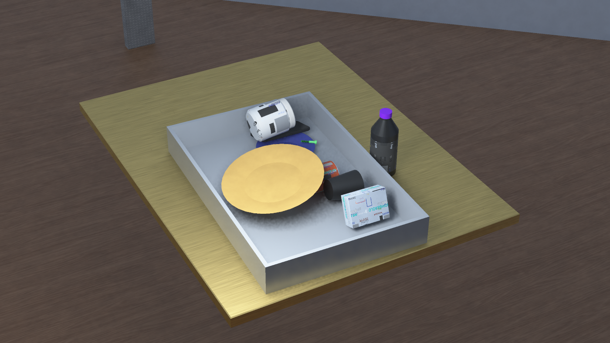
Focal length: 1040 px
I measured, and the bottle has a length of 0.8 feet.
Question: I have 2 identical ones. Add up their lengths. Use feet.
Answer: Going by the figure you gave, it's 1.6 feet.

